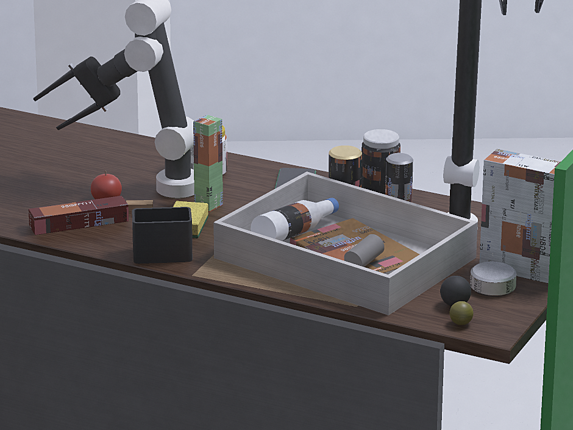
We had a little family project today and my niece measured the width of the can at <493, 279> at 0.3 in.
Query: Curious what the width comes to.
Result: Roughly 0.3 feet. The 0.3 in figure must have the wrong number or unit.
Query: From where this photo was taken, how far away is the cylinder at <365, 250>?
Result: Its depth is about 13.6 feet.
